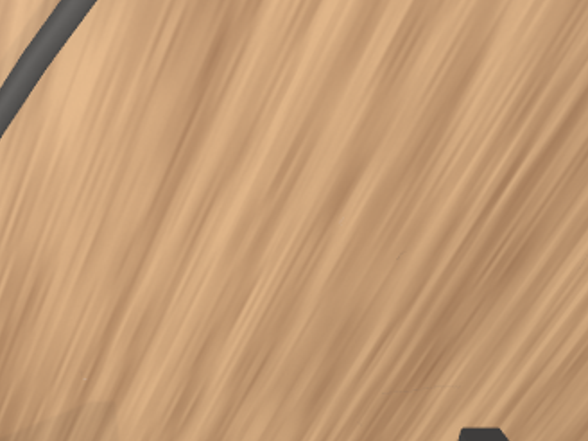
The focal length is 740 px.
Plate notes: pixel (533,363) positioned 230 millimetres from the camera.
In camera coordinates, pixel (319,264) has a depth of 203 millimetres.
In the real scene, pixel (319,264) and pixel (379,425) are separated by 59 millimetres, point to point.
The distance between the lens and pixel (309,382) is 218 millimetres.
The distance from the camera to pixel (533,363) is 230 millimetres.
